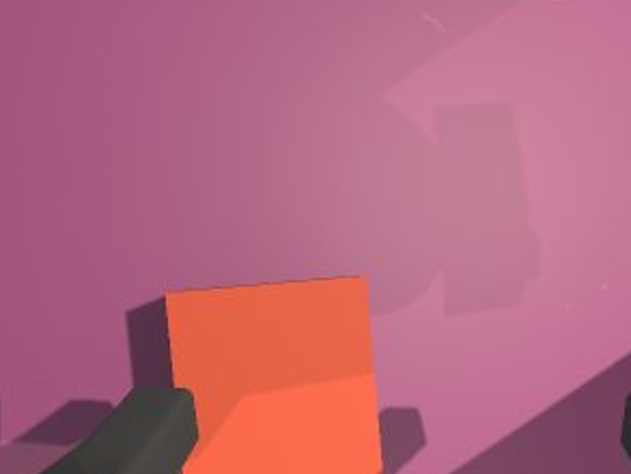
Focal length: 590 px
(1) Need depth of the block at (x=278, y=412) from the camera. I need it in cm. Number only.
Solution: 12.2
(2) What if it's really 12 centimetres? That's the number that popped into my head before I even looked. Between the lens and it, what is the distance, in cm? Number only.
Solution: 12.2
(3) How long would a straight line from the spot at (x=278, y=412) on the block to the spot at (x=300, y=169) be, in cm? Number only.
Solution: 6.1
